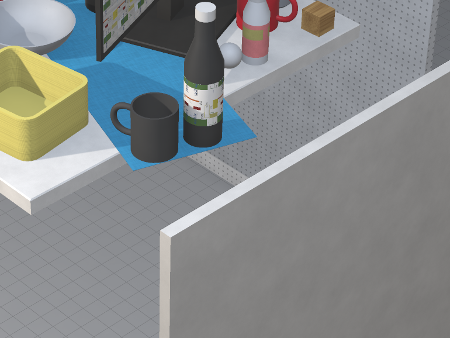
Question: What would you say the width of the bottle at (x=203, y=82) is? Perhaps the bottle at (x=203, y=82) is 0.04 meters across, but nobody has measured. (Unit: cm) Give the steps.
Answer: Depth ≈ 233.8 cm
Endpoints: (184, 74), (224, 75)
Apparent span = sqrt((224 - 184)^2 + (75 - 74)^2) = 40 px
Focal length ≈ 1580 px
Physical span = depth * apparent span / focal length = 233.8 * 40 / 1580 = 5.9 cm
